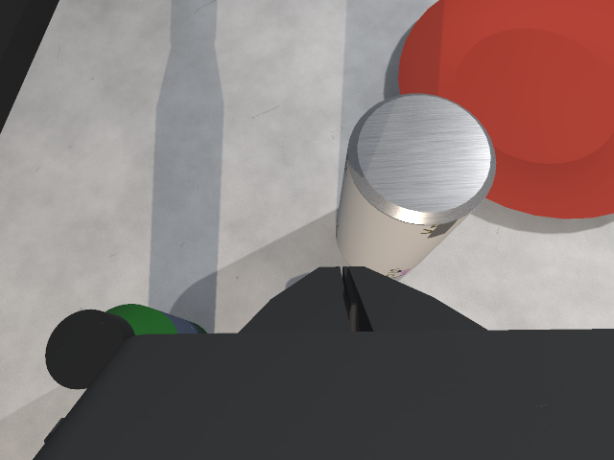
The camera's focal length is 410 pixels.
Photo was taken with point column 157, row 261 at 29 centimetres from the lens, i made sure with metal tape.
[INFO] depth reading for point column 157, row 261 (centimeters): 29
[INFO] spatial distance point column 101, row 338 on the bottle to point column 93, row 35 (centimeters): 31
